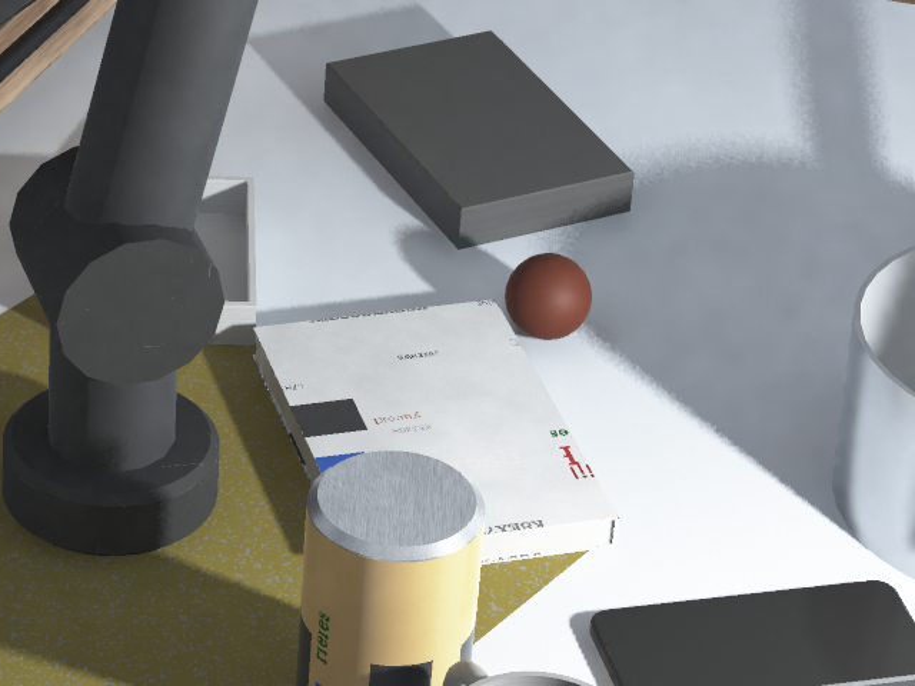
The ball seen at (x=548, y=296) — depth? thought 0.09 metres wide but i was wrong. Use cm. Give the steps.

Real size ≈ 4.2 cm
Edges: (505, 296), (591, 296)
Size in pixels = 591 - 505 = 86 px
Focal length ≈ 3660 px
Distance from the camera = focal length · real size / size in pixels = 3660 · 4.2 / 86 = 178.7 cm
